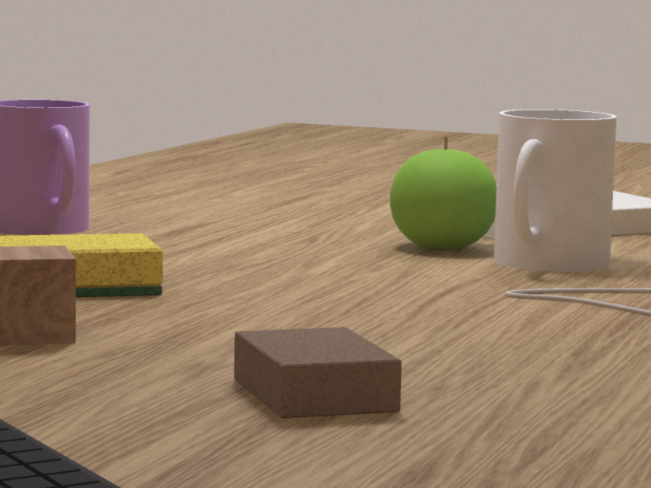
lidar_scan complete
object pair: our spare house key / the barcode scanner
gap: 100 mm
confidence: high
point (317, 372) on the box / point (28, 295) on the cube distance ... 228 mm.
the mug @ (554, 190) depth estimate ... 1420 mm.
